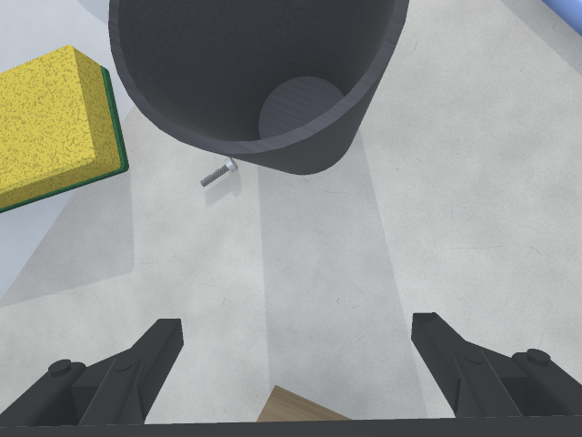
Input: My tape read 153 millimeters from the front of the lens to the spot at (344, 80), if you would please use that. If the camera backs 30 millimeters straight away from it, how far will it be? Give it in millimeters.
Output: 183 millimeters
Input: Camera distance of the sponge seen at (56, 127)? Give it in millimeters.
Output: 168 millimeters
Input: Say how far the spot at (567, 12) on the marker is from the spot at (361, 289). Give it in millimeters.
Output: 154 millimeters
